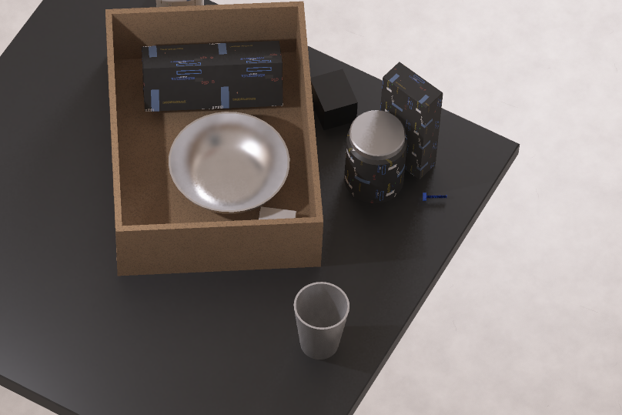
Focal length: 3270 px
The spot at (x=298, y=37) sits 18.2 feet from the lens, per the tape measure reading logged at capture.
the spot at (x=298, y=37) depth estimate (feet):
18.2
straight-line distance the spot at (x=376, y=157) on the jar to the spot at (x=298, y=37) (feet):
1
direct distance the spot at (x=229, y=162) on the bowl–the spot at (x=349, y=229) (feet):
0.8
